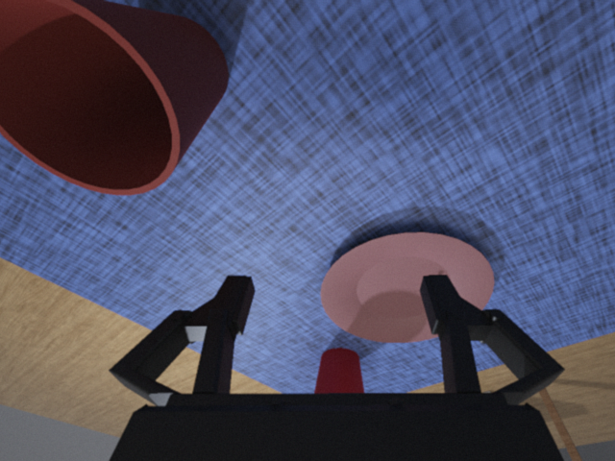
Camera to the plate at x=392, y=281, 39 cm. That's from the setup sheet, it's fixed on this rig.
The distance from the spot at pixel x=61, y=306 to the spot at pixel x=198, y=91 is 319.9 cm.
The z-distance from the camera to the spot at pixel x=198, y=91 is 18.6 cm.
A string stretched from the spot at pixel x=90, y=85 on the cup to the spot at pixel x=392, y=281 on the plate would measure 36 cm.
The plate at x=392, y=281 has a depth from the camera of 39 cm.
